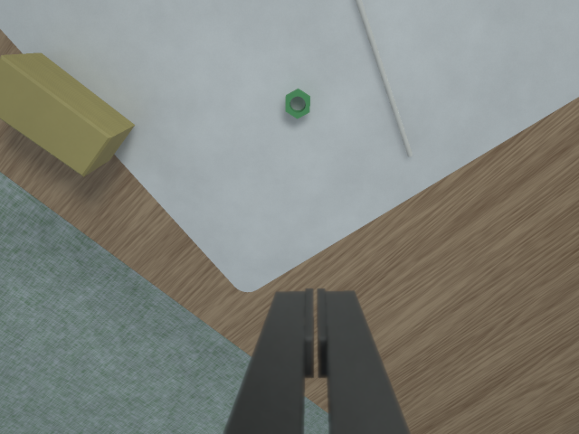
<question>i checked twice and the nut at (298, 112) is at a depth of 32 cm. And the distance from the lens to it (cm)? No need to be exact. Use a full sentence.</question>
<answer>The distance between the lens and the nut at (298, 112) is 32 cm.</answer>
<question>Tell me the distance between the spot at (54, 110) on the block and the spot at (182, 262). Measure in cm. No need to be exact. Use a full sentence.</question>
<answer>Taking depth into account, the spot at (54, 110) on the block and the spot at (182, 262) are 17 cm apart.</answer>
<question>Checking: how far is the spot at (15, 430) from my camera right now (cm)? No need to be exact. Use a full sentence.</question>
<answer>The camera sees the spot at (15, 430) at a depth of 151 cm.</answer>
